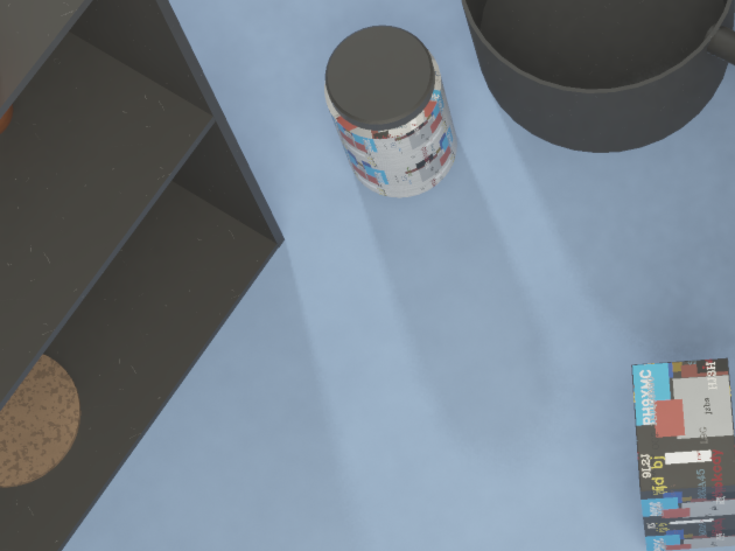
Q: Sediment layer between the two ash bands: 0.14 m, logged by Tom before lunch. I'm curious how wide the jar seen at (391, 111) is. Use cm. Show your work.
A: Depth: about 159.0 cm
Edges: (336, 129), (445, 93)
Size in pixels = sqrt((445 - 336)^2 + (129 - 93)^2) = 115 px
Focal length: about 2290 px
True size = depth * size in pixels / focal length = 159.0 * 115 / 2290 = 8.0 cm
